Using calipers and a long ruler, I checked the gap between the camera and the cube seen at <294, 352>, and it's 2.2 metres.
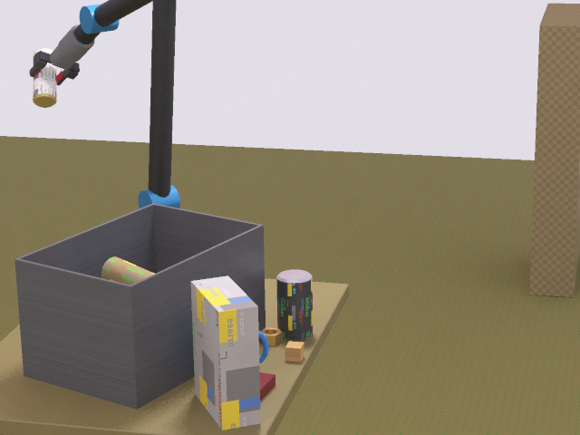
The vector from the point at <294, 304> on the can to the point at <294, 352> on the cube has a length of 0.1 metres.
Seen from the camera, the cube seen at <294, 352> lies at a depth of 2.2 metres.
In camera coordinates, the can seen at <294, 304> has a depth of 2.3 metres.
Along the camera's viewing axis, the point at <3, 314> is 4.3 metres out.
